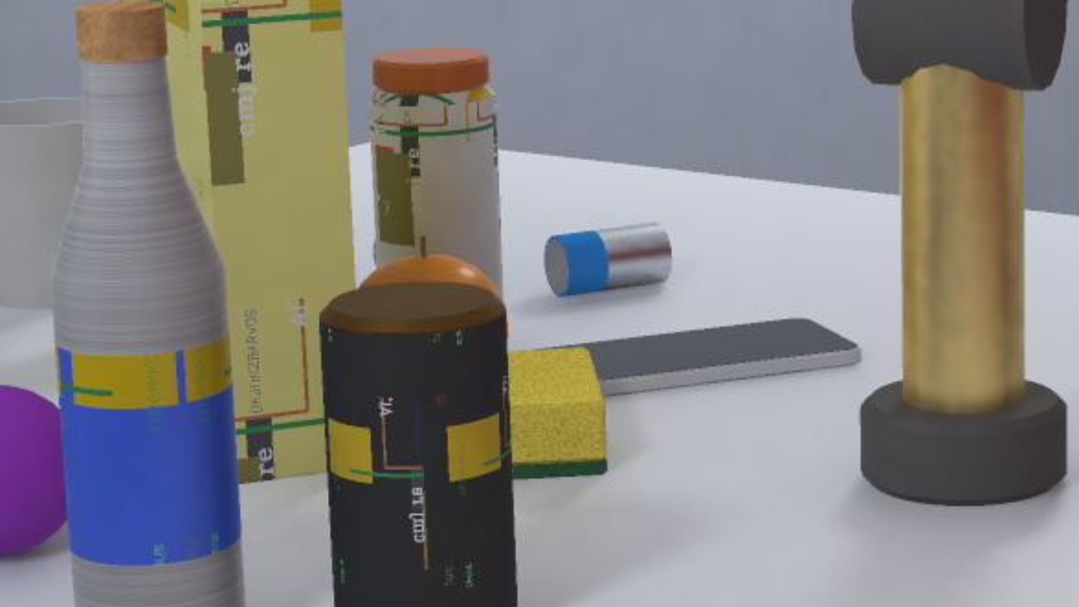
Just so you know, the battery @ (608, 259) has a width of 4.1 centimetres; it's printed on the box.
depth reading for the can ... 136.6 centimetres
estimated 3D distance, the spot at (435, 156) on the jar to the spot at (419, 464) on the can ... 53 centimetres
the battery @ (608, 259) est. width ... 4.1 centimetres
